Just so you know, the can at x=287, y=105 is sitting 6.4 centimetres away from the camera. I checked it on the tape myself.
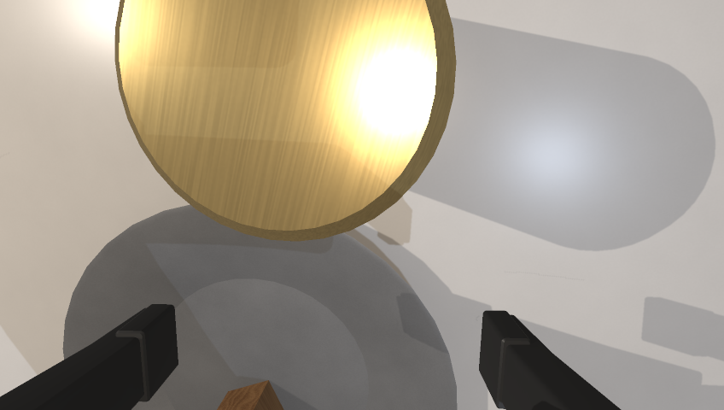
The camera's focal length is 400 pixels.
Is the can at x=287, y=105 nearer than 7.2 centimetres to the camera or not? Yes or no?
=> yes
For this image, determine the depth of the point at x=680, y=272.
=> 14.8 centimetres
